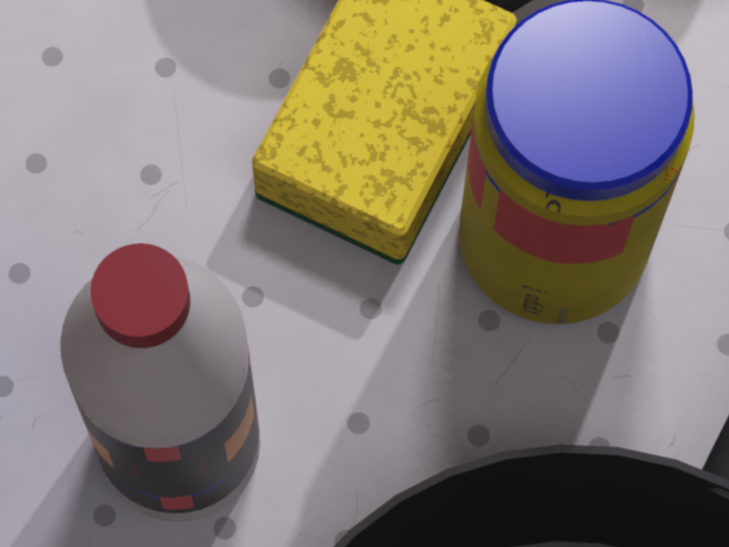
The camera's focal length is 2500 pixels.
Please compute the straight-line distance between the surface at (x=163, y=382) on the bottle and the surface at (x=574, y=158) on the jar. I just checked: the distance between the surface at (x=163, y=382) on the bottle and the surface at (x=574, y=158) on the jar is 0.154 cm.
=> That 0.154 cm doesn't fit this picture. I'd estimate 0.154m.
